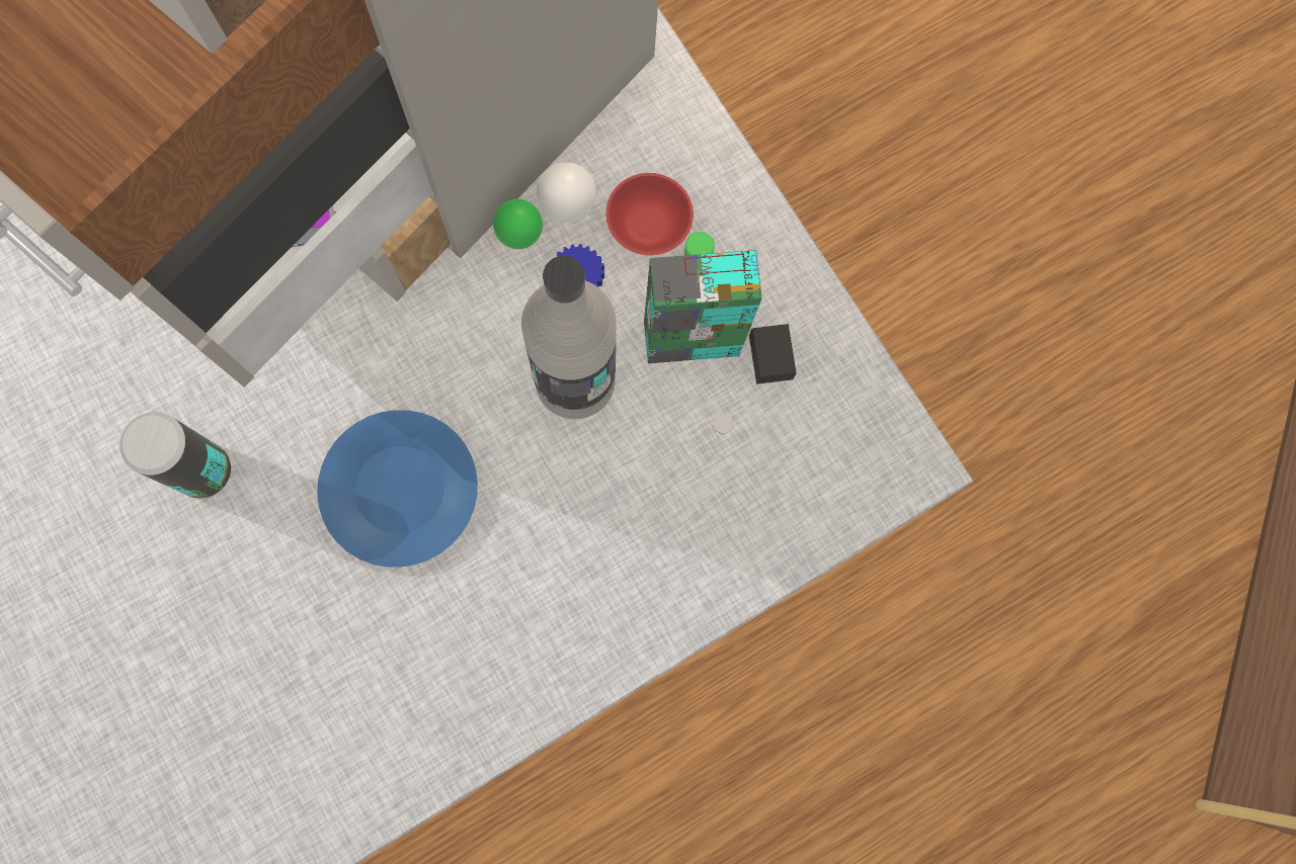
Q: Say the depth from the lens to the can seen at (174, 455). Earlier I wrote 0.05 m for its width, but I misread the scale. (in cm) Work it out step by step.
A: Physical size ≈ 5.0 cm
Edges: (162, 482), (189, 428)
Size in the image = √((189 − 162)² + (482 − 428)²) = 60 px
Focal length ≈ 1230 px
Depth = focal length × physical size / size in the image = 1230 × 5.0 / 60 = 102.5 cm
